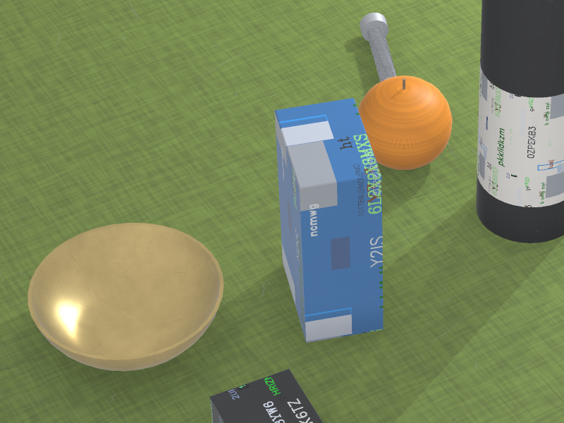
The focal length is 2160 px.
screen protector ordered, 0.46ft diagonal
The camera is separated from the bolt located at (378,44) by 6ft.
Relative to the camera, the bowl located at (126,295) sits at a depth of 6ft.
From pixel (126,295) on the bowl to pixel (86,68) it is 1ft.
